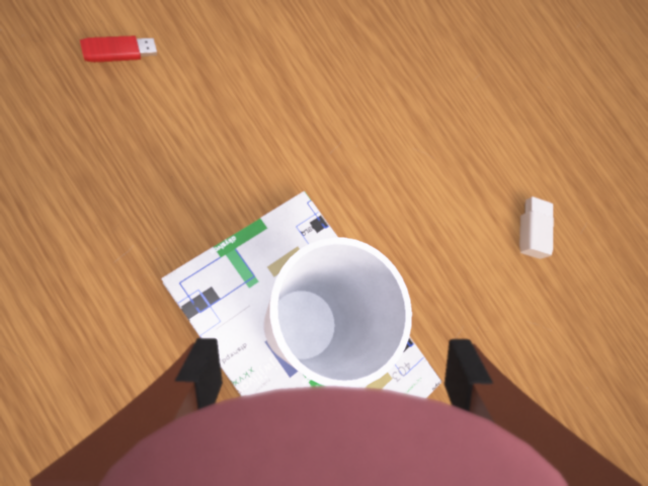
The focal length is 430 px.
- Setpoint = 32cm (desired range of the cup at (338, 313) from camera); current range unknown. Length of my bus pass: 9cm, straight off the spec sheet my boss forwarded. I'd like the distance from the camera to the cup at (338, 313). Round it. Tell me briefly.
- 28cm or so.
